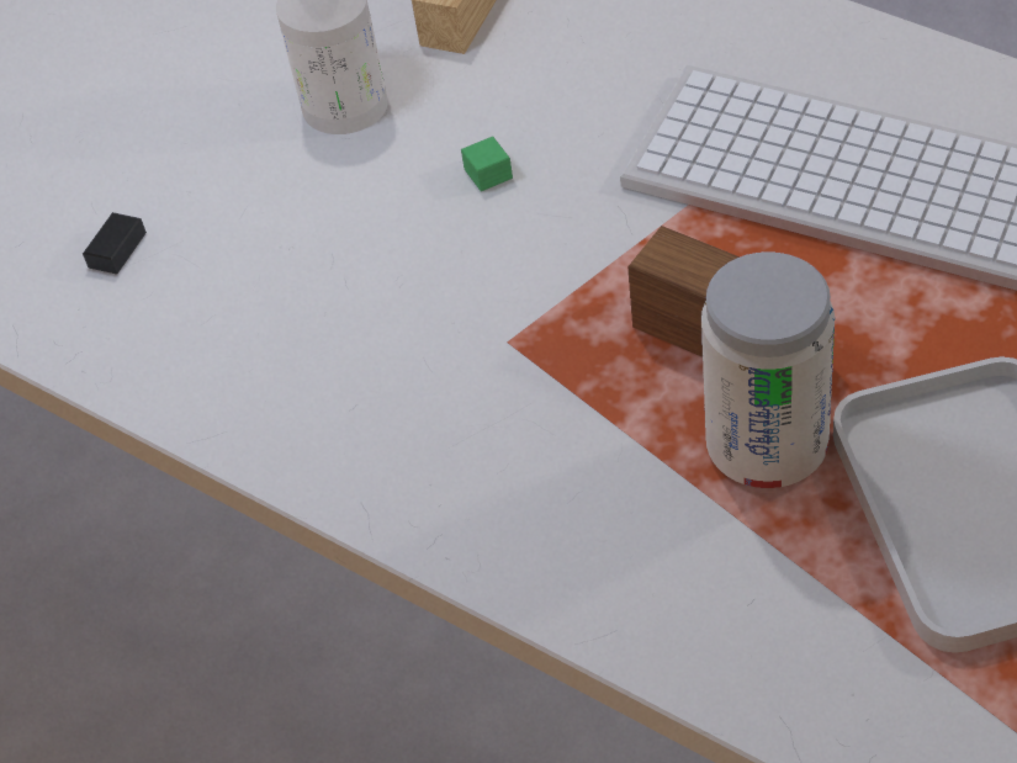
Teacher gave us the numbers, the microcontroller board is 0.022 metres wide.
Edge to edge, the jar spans 0.074 metres.
